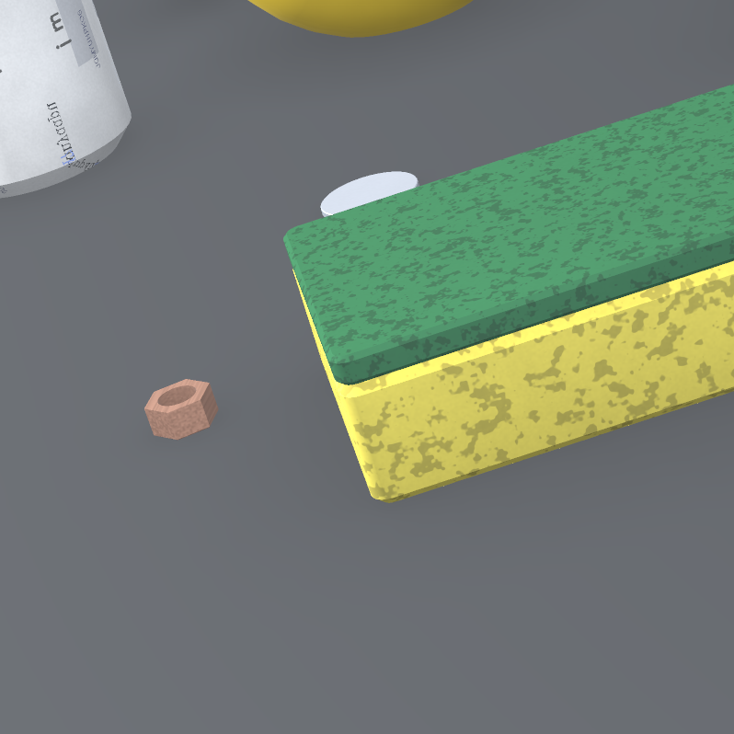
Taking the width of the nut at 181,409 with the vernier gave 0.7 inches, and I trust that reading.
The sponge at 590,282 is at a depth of 17.6 inches.
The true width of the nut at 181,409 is 0.7 inches.
